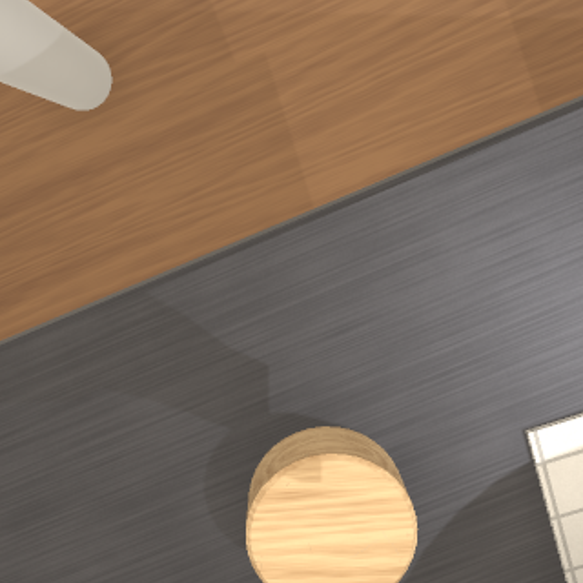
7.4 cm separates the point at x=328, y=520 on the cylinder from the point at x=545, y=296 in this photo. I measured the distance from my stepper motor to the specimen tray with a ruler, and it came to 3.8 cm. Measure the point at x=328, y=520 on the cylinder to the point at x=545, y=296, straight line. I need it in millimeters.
74 mm

